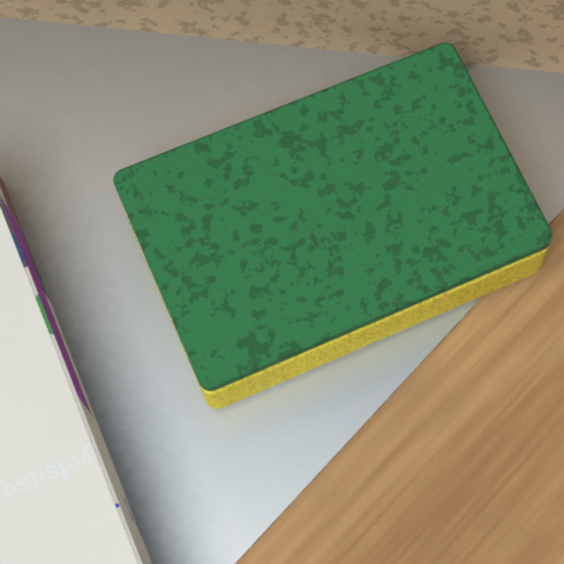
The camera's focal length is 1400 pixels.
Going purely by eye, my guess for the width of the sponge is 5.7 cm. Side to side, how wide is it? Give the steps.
Depth ≈ 40.4 cm
Edges: (287, 103), (387, 336)
Size in the image = sqrt((387 - 287)^2 + (336 - 103)^2) = 254 px
True size = depth * size in the image / focal length = 40.4 * 254 / 1400 = 7.3 cm
